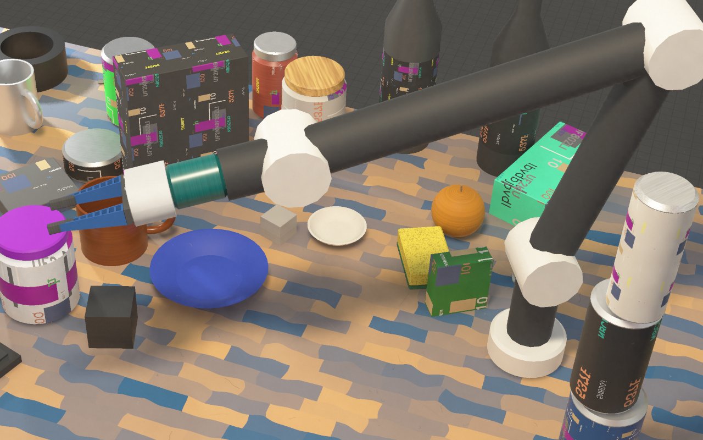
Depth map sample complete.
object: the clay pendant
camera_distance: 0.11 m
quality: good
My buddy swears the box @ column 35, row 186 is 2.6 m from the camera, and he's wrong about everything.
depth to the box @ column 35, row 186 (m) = 1.54
